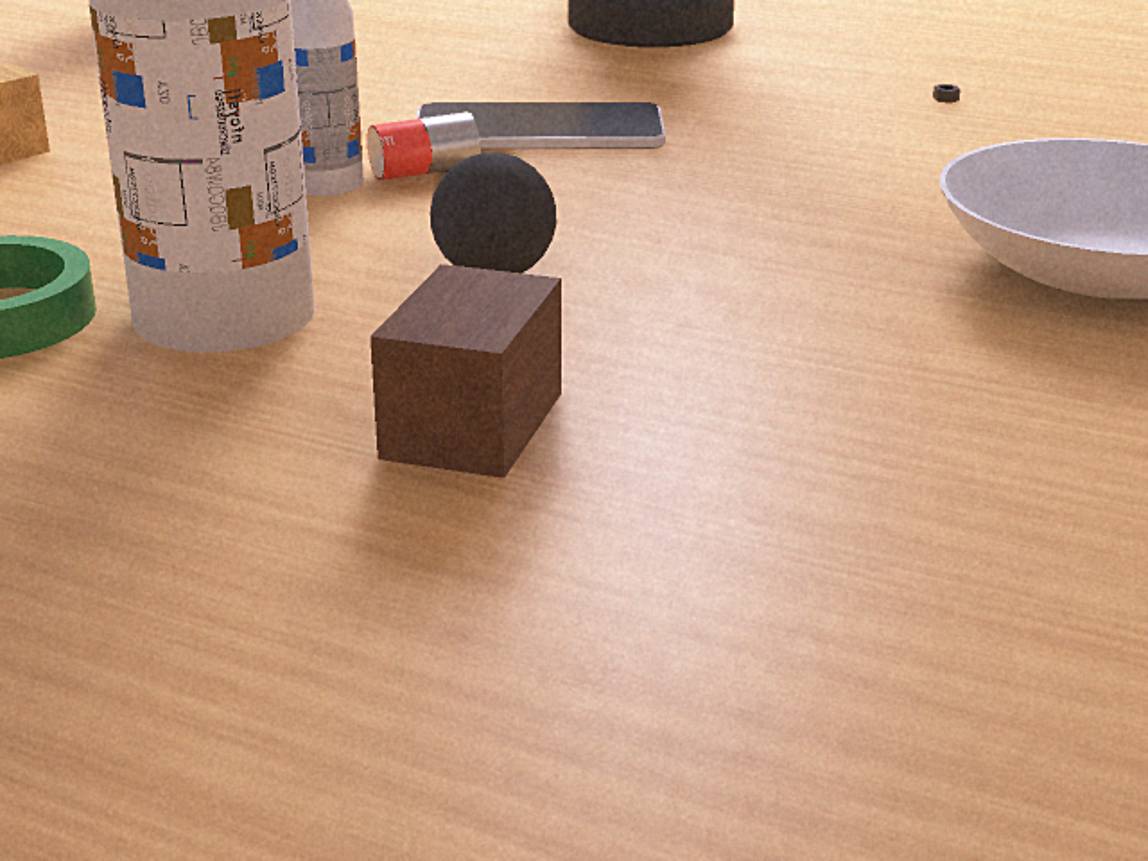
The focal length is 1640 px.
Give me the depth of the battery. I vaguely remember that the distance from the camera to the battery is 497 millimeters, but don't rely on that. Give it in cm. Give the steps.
True size ≈ 3.1 cm
Opposite edges: (420, 119), (427, 173)
Size in pixels = √((427 - 420)² + (173 - 119)²) = 54 px
Distance from the camera = focal length × true size / size in pixels = 1640 × 3.1 / 54 = 94.1 cm
